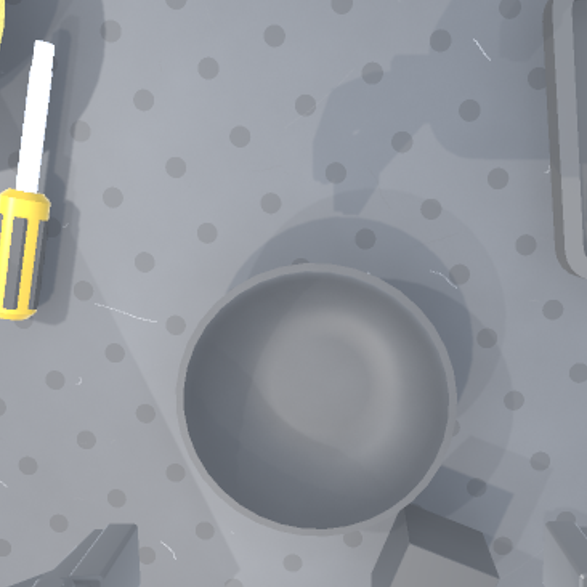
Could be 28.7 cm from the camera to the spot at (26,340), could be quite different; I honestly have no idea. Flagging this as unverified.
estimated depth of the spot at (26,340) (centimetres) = 29.1
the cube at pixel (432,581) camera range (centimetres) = 24.6
